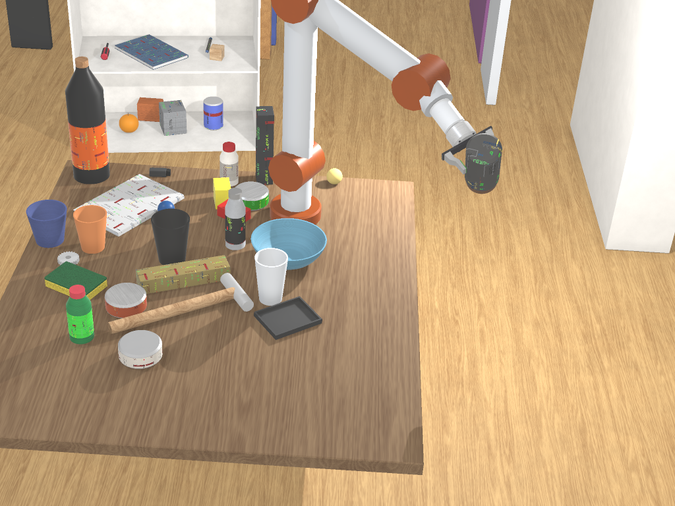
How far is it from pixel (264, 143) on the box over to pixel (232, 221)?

Somewhere around 1 ft.

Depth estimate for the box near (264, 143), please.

The depth is 8.7 ft.

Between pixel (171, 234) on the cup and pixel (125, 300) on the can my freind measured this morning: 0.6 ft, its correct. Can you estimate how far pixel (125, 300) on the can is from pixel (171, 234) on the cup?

0.6 ft

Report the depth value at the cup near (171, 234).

The camera is 7.6 ft from the cup near (171, 234).

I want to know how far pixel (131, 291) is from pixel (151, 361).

Straight line: 0.7 ft.

